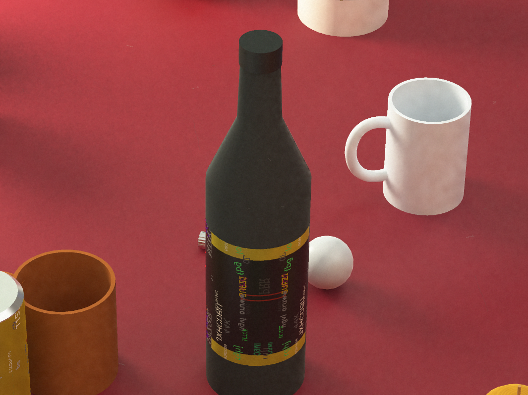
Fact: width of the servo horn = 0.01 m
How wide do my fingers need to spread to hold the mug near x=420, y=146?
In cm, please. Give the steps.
Depth ≈ 176.4 cm
Opposite edges: (347, 139), (467, 150)
Size in pixels = √((467 − 347)² + (150 − 139)²) = 121 px
Focal length ≈ 2110 px
Physical size = depth × size in pixels ÷ focal length = 176.4 × 121 ÷ 2110 = 10.1 cm
